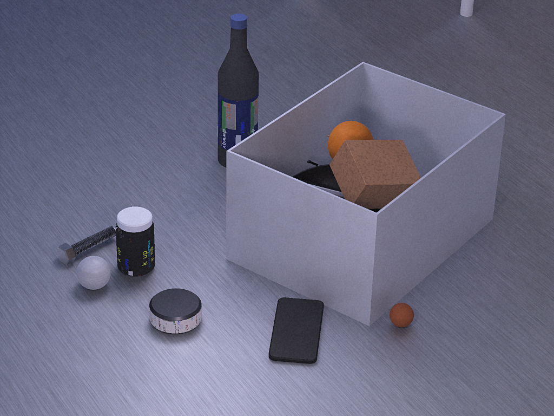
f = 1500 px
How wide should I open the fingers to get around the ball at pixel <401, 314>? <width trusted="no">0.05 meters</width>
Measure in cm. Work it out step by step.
Depth ≈ 243.7 cm
Opposite edges: (389, 314), (413, 314)
Apparent span = 413 - 389 = 24 px
Real span = depth × apparent span / focal length = 243.7 × 24 / 1500 = 3.9 cm
